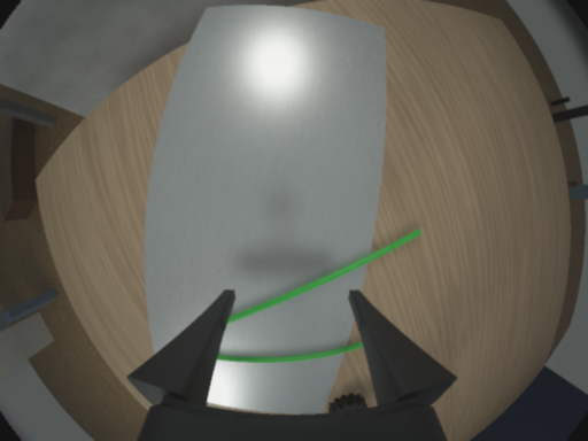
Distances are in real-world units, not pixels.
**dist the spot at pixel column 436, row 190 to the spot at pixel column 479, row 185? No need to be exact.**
About 8 centimetres

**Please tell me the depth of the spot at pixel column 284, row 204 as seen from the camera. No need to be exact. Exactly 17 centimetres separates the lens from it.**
17 centimetres

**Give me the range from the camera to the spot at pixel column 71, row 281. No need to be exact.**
About 16 centimetres

